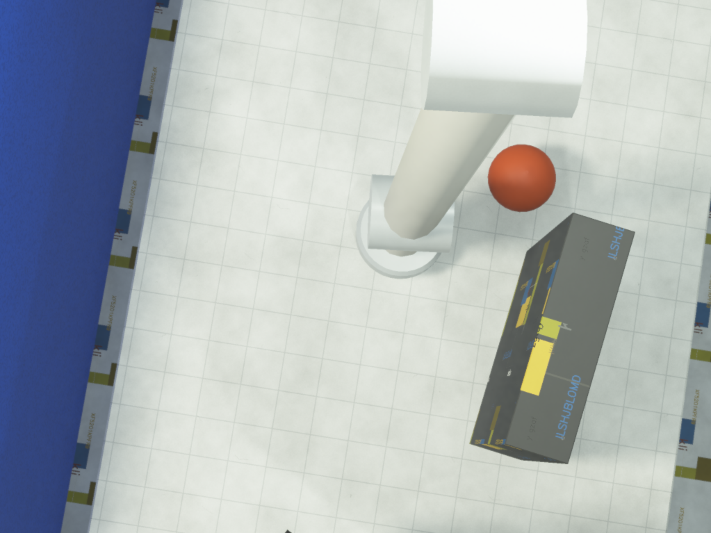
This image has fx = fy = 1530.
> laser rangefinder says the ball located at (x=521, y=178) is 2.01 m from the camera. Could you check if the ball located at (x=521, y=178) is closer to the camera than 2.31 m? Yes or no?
yes
